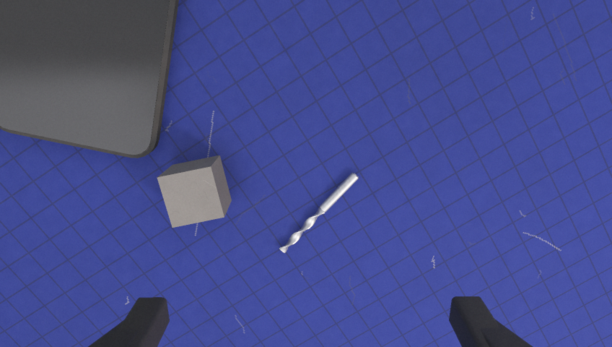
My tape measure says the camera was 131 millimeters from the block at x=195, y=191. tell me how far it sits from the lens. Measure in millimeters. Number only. 131
